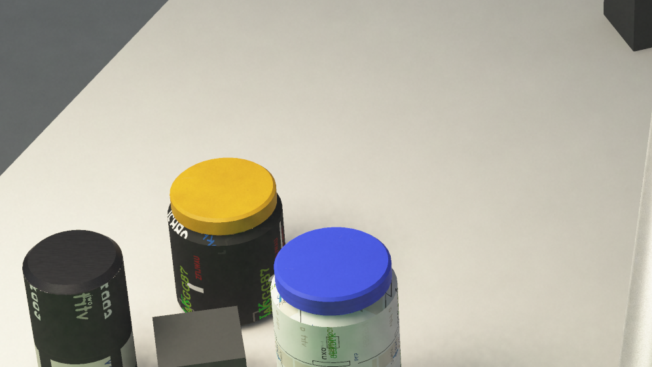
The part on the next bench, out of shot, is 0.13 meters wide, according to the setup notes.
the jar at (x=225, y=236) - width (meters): 0.08
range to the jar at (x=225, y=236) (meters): 1.59
